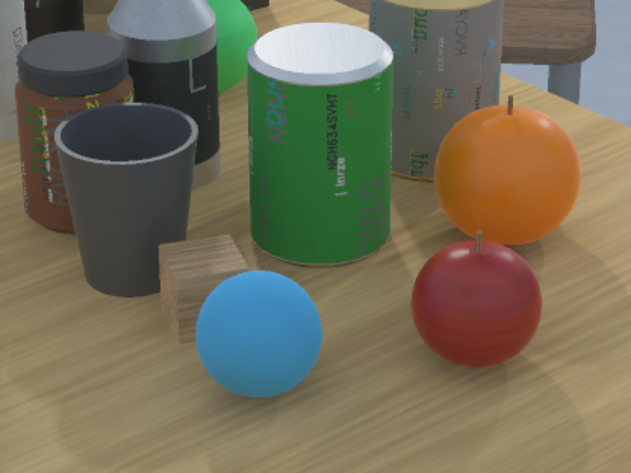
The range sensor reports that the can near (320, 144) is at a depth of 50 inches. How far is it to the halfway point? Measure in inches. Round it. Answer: 25 inches
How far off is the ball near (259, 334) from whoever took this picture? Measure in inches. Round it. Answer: 45 inches
